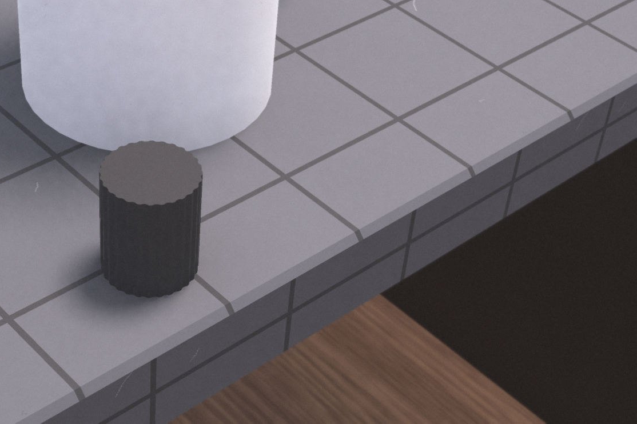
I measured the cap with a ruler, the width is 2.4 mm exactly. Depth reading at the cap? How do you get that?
2.4 mm can't be right, so I'll go by the picture.
Real span ≈ 2.4 cm
Endpoints: (99, 219), (200, 219)
Apparent span = 200 - 99 = 101 px
Focal length ≈ 1350 px
Depth = focal length · real span / apparent span = 1350 · 2.4 / 101 = 32.1 cm
